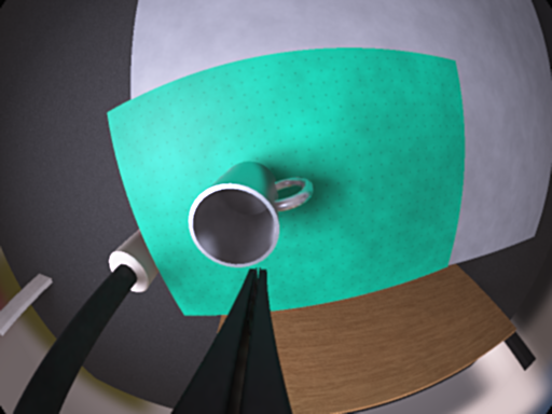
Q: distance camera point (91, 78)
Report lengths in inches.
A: 26.9 in
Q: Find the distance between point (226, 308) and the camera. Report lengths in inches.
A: 13.6 in
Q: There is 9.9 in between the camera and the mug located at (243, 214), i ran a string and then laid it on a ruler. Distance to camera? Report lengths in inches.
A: 9.9 in
